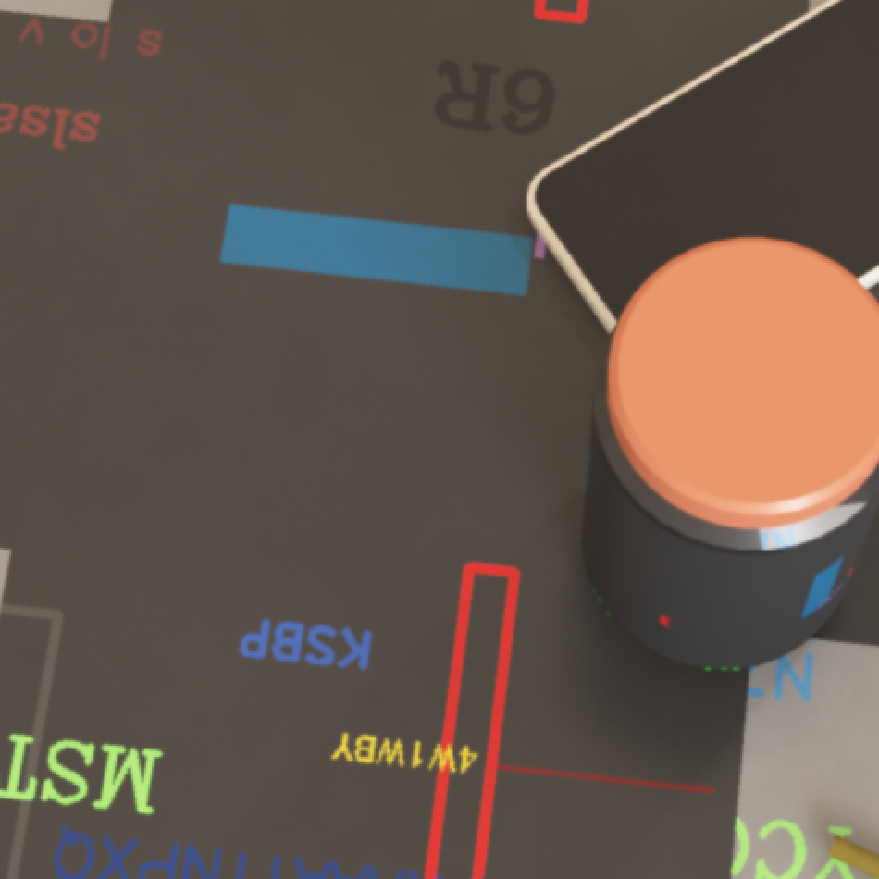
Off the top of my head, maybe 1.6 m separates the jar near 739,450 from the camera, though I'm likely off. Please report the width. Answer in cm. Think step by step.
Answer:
Depth ≈ 72.8 cm
Edges: (593, 406), (878, 500)
Size in pixels = √((878 − 593)² + (500 − 406)²) = 300 px
Focal length ≈ 3120 px
Physical size = depth × size in pixels / focal length = 72.8 × 300 / 3120 = 7.0 cm
